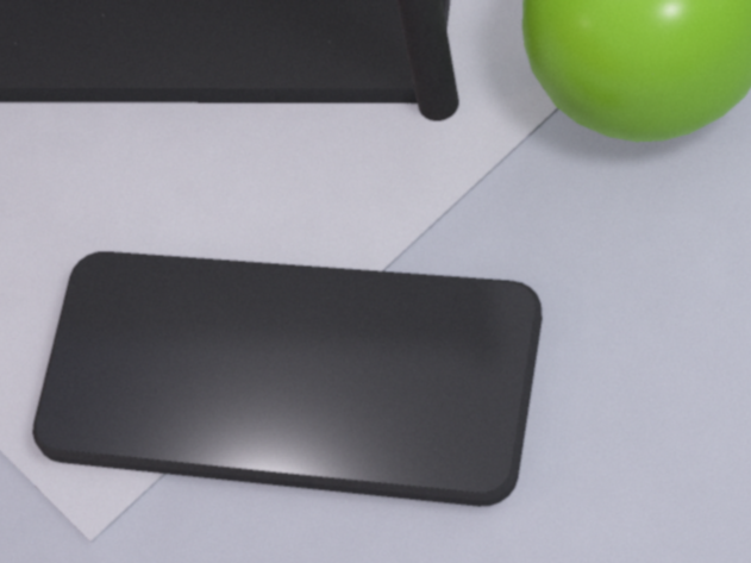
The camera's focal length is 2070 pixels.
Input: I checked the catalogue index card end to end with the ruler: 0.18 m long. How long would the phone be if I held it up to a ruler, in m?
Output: Around 0.16 m, longest side.
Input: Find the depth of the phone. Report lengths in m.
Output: It's about 0.65 m away.
